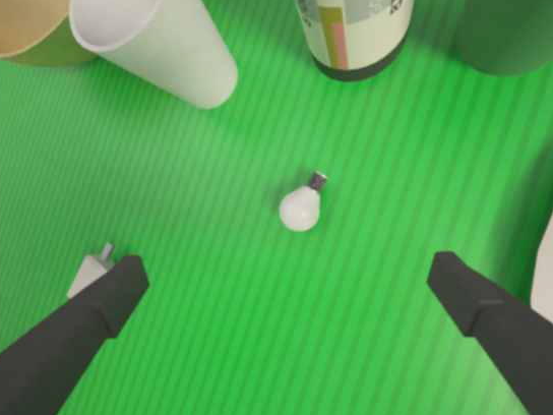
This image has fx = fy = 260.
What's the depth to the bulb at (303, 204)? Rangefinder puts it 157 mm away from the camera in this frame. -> That's 157 mm.
